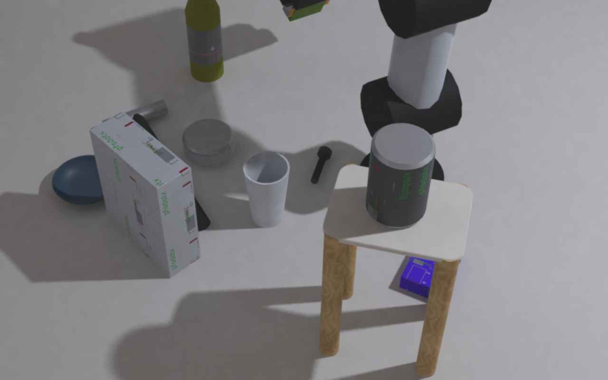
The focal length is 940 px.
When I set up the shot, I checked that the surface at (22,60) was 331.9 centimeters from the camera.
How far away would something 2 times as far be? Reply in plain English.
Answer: That would be 663.8 centimeters.
